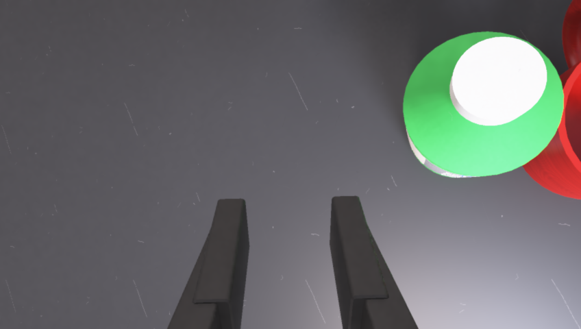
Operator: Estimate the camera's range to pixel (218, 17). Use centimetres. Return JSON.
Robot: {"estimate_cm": 34.5}
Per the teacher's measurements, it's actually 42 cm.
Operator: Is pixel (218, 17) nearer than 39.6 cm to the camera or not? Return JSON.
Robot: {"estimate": false}
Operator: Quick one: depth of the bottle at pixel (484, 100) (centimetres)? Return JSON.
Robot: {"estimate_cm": 16.5}
